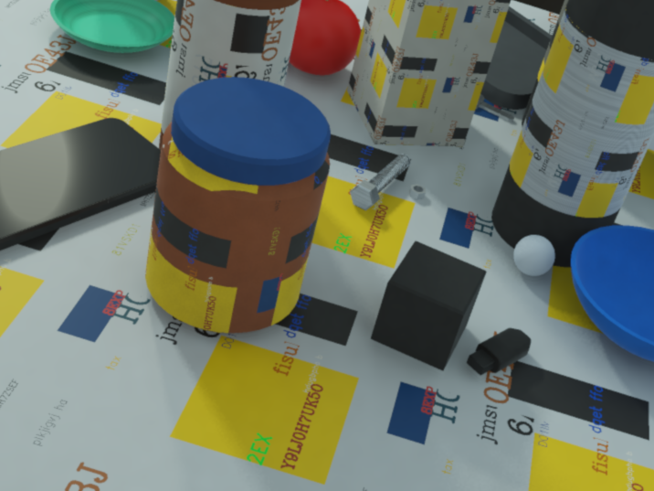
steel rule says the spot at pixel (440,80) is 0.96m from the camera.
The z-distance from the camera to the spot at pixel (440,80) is 0.96m.
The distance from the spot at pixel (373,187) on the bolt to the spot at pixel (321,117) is 0.19m.
